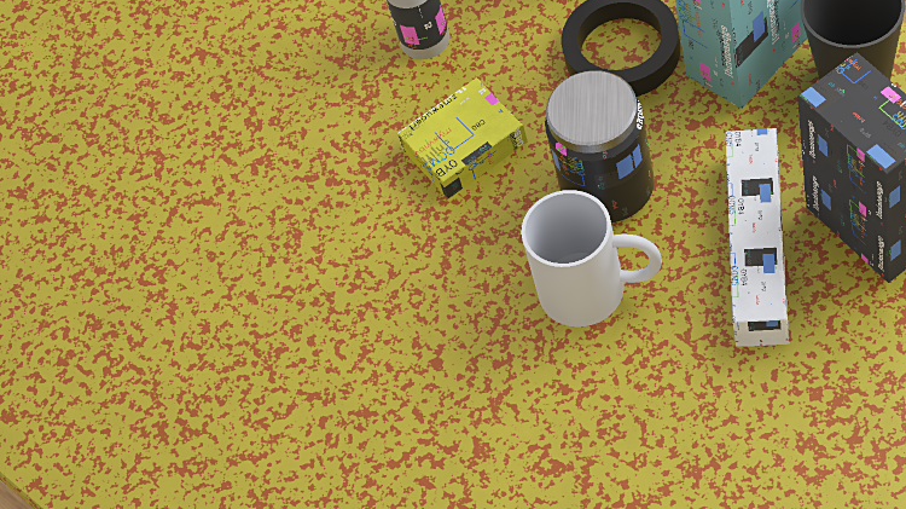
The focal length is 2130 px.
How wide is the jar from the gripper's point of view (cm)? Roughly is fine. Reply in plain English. roughly 8 cm
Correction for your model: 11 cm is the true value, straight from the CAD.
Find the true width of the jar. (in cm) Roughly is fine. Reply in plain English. 11 cm wide.
